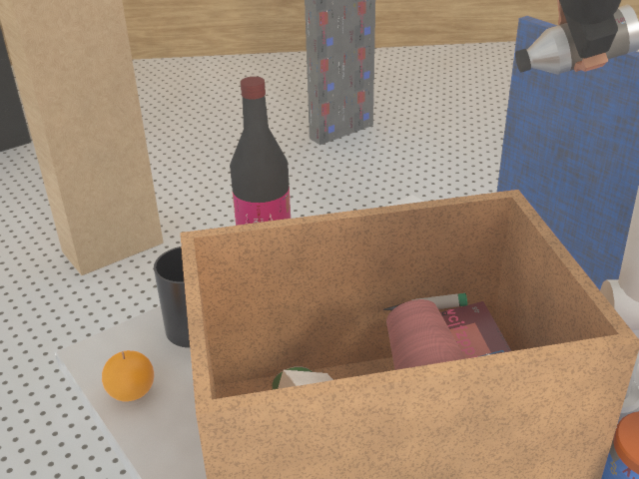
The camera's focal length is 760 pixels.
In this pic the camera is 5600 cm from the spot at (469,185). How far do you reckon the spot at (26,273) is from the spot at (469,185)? It comes to 144.4 cm.
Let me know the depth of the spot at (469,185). That 5600 cm doesn't fit this picture. I'd estimate 259.8 cm.
